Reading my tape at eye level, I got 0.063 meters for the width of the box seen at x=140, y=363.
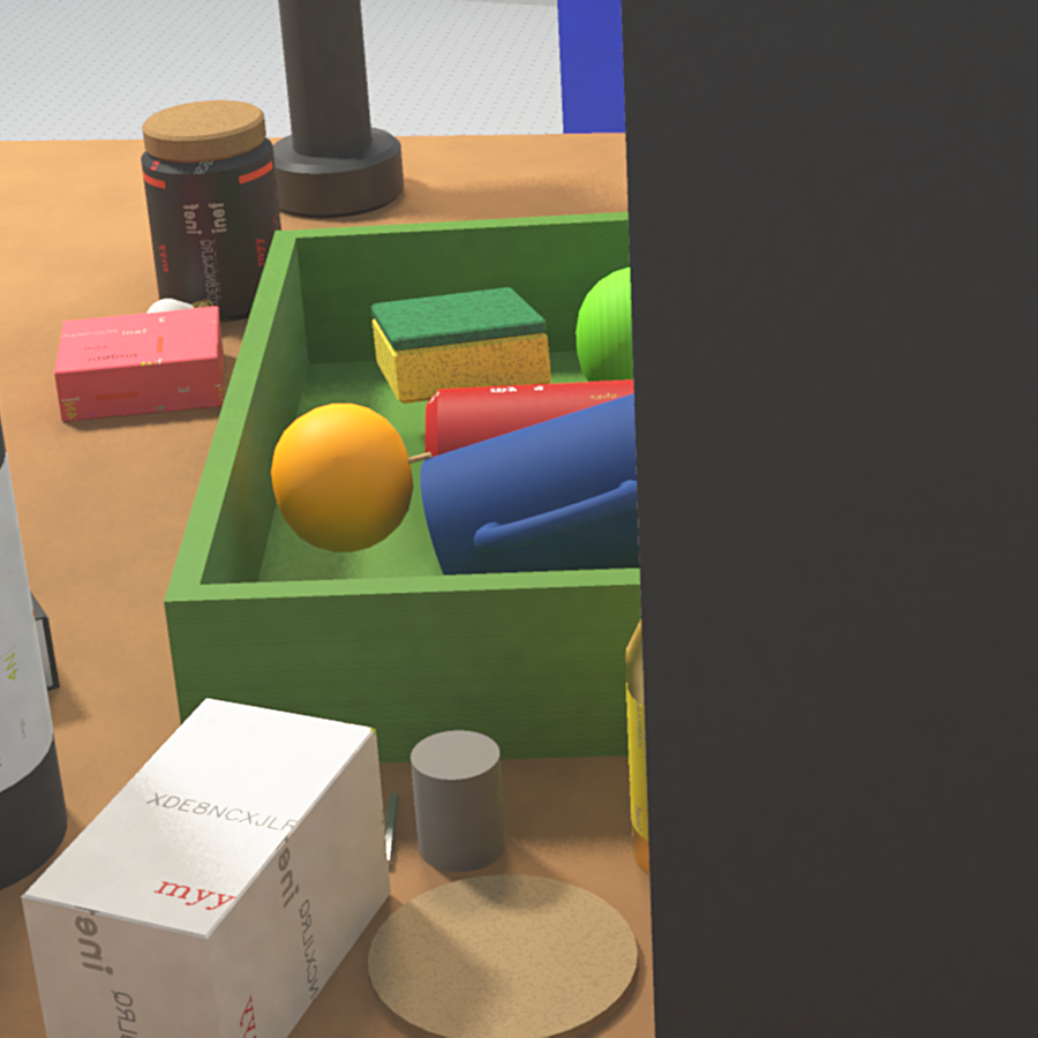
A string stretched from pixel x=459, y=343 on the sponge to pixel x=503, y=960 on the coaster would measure 0.255 meters.
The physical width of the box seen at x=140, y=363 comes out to 0.063 meters.
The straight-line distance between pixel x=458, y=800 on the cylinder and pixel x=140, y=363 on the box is 0.323 meters.
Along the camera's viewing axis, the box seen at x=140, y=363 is 0.868 meters out.
